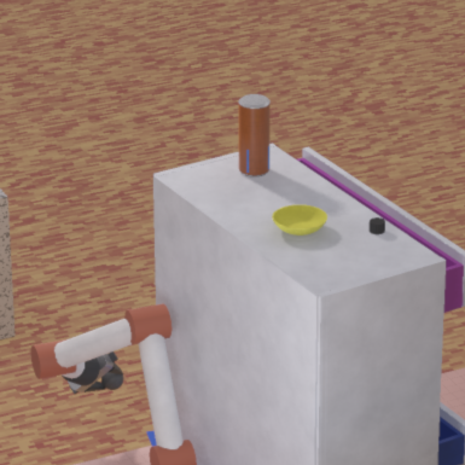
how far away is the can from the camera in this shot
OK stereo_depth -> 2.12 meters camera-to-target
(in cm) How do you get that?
Distance ~ 212.0 cm (your figure)
So the depth is 212.0 cm.
